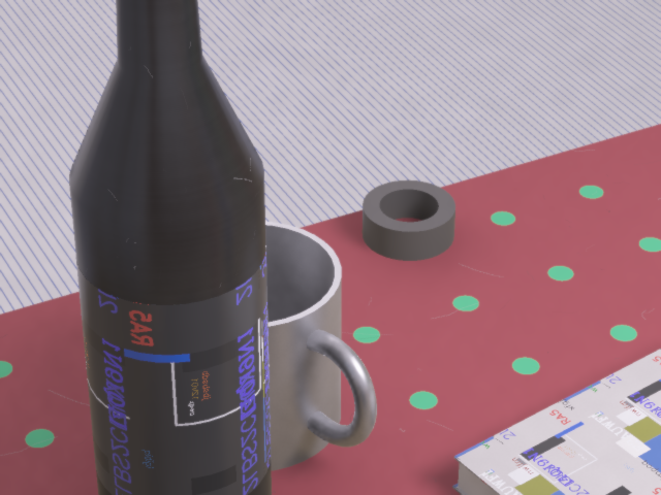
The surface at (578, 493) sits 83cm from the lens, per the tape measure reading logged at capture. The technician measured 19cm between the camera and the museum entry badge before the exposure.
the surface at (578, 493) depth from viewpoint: 83cm
